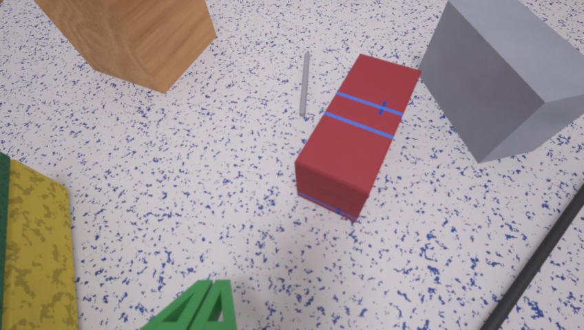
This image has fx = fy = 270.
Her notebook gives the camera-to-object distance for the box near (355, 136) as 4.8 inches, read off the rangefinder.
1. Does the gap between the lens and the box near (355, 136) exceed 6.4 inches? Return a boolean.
false
